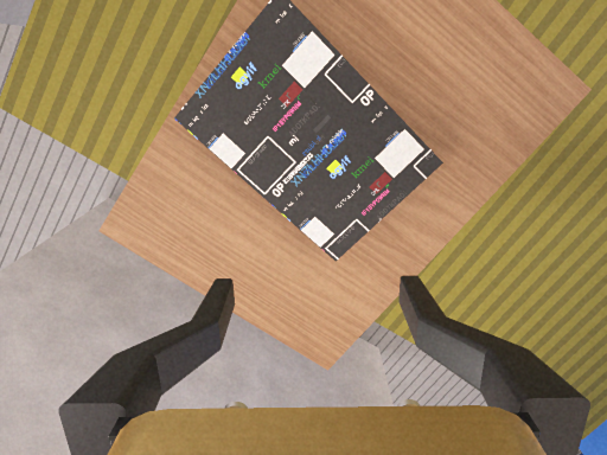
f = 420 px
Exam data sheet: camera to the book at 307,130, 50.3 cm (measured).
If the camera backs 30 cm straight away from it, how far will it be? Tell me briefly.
That would be 80.3 cm.
